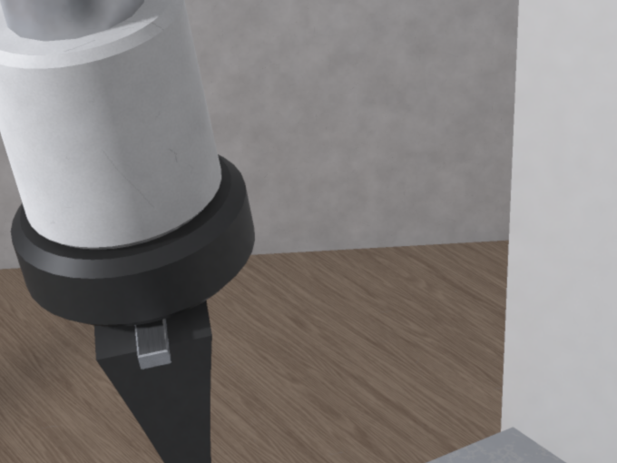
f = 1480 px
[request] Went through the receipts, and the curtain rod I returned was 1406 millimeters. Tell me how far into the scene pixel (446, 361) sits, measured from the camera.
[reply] roughly 2517 millimeters
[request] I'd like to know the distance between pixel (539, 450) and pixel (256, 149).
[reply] roughly 1912 millimeters
